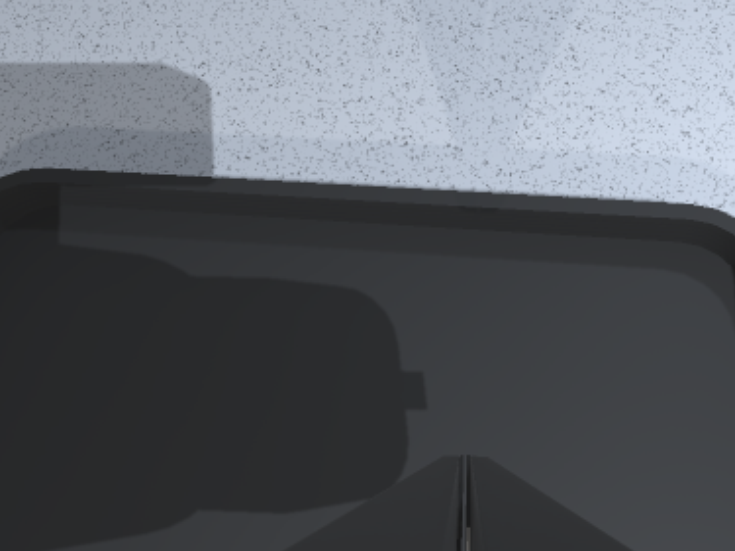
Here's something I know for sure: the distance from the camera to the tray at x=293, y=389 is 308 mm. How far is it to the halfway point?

154 mm

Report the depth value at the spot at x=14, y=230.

364 mm

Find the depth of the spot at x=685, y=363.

282 mm

